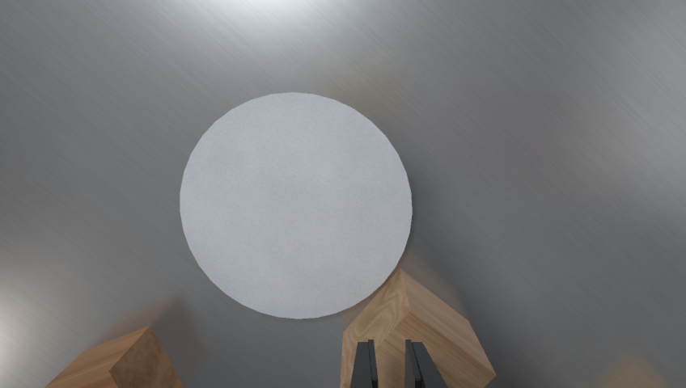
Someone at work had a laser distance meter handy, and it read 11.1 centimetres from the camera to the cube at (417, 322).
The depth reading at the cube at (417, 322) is 11.1 centimetres.
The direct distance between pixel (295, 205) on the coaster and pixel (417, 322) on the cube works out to 4.8 centimetres.
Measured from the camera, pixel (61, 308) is 14.5 centimetres away.
